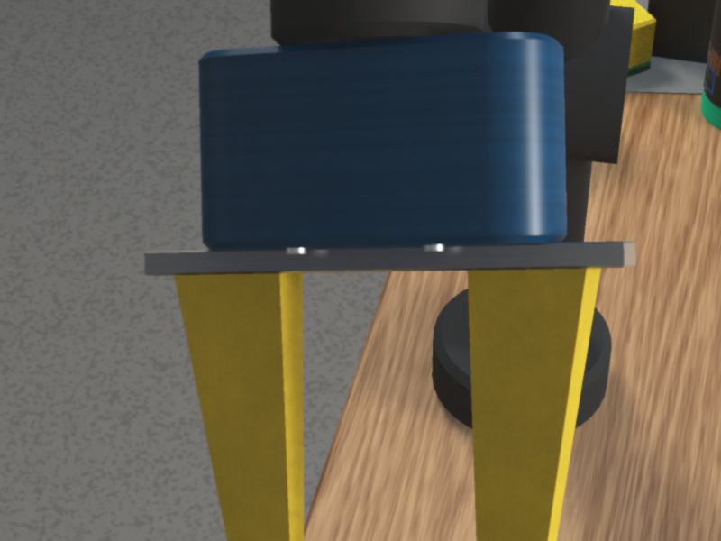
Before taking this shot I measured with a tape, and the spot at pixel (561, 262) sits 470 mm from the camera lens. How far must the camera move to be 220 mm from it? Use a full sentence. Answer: That comes to 250 mm.
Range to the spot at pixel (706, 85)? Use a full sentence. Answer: The spot at pixel (706, 85) sits 1234 mm from the camera.
